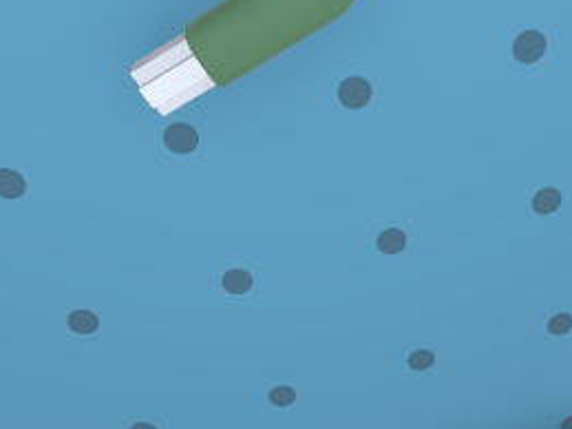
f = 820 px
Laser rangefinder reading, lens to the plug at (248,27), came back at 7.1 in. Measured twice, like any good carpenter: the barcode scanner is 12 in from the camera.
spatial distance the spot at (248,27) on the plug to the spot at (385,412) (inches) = 5.2
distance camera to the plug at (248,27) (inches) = 7.1
